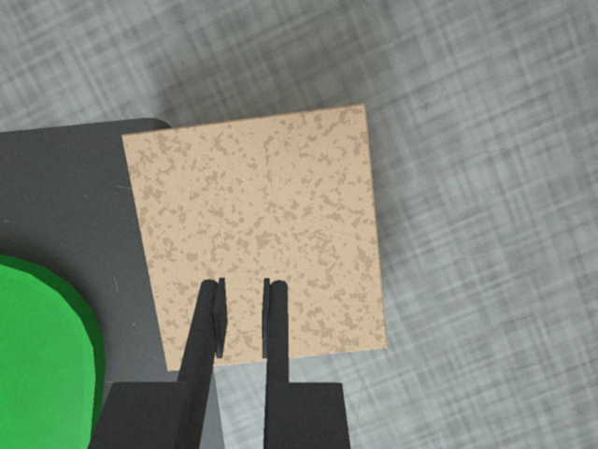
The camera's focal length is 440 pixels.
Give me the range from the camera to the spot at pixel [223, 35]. approx. 22 cm
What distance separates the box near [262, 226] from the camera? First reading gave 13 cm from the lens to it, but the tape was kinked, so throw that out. approx. 19.5 cm
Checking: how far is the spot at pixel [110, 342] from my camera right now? approx. 25.2 cm
